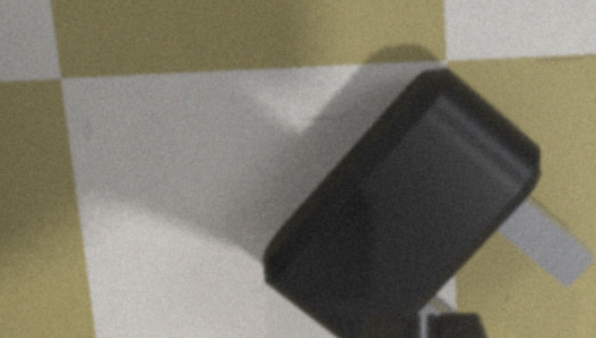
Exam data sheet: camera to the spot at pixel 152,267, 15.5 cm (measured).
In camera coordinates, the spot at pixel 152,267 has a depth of 15.5 cm.
